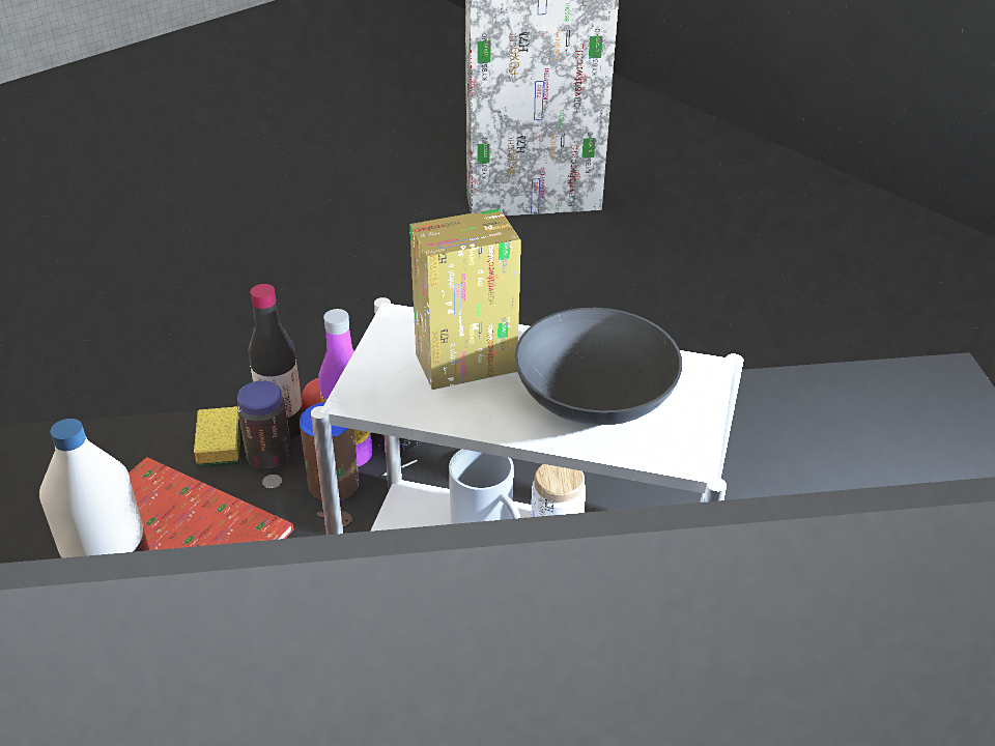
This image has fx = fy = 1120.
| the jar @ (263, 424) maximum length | 11.8 cm |
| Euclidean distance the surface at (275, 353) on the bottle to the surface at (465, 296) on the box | 43.3 cm |
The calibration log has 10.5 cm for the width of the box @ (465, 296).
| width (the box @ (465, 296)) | 10.5 cm |
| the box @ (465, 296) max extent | 17.5 cm |
